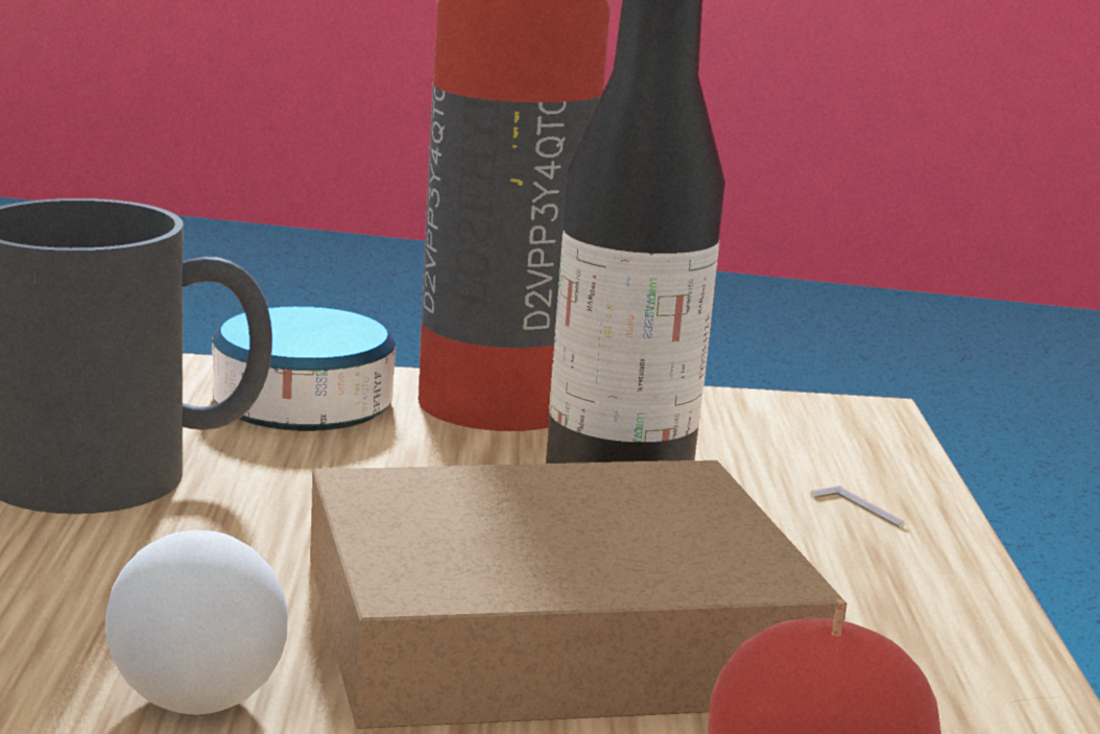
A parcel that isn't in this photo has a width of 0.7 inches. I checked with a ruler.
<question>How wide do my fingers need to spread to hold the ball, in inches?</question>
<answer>2.2 inches</answer>
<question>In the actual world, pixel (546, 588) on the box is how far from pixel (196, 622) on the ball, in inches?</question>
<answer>4.5 inches</answer>
